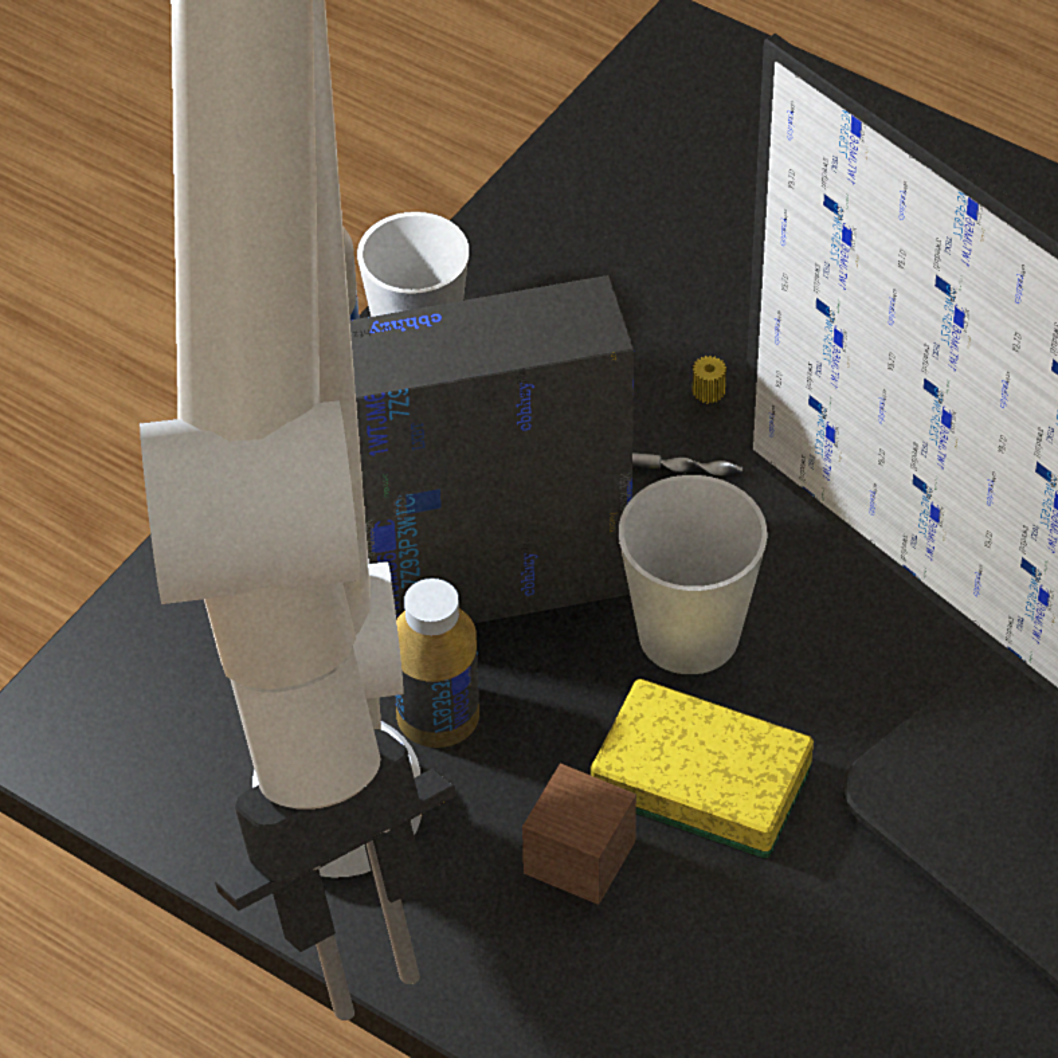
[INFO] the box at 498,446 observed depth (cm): 193
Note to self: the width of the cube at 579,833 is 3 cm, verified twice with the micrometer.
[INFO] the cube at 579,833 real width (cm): 3
